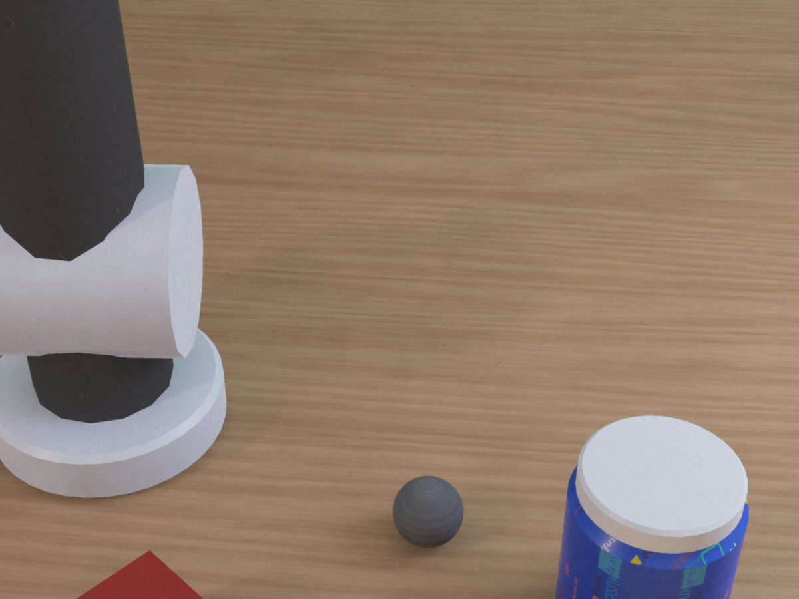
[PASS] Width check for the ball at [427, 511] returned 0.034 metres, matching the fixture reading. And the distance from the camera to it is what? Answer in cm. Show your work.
Physical size ≈ 3.4 cm (from the question)
Endpoints: (402, 486), (453, 536)
Apparent size = √((453 - 402)² + (536 - 486)²) = 71 px
Focal length ≈ 1310 px
Depth = focal length × physical size / apparent size = 1310 × 3.4 / 71 = 62.7 cm
